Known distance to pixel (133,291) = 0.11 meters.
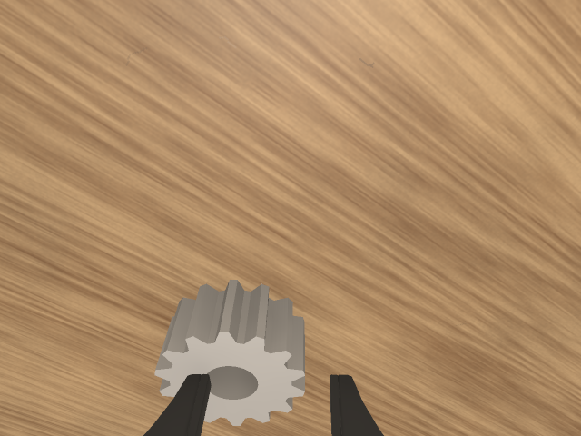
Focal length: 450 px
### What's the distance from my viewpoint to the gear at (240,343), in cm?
9.6

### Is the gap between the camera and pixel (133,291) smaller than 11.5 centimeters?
yes

